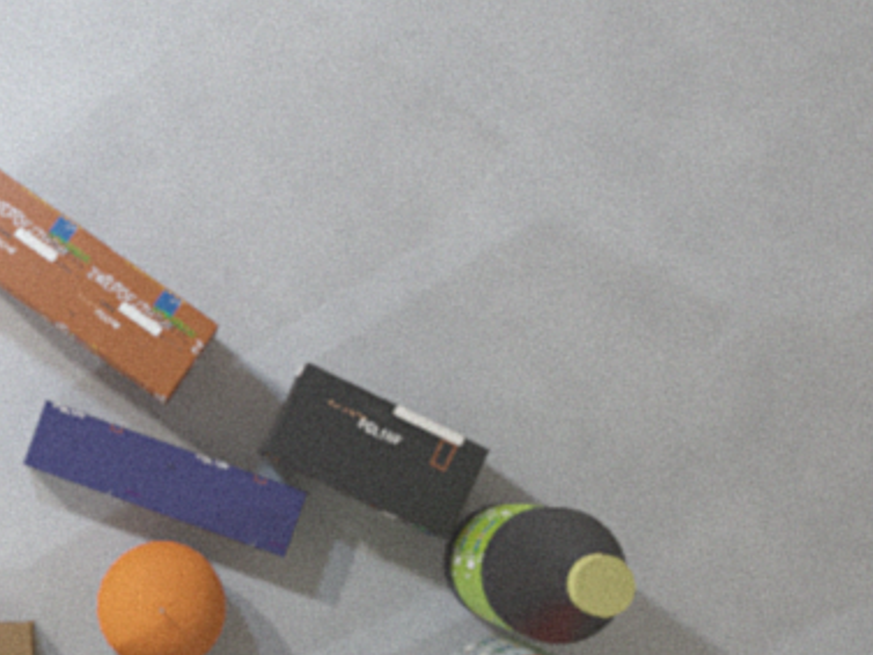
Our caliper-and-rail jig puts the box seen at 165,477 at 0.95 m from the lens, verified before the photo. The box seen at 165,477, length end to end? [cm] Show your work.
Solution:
Distance ≈ 95.0 cm (your figure)
Endpoints: (36, 432), (295, 525)
Size in the image = √((295 − 36)² + (525 − 432)²) = 275 px
Focal length ≈ 2010 px
True size = distance × size in the image / focal length = 95.0 × 275 / 2010 = 13.0 cm
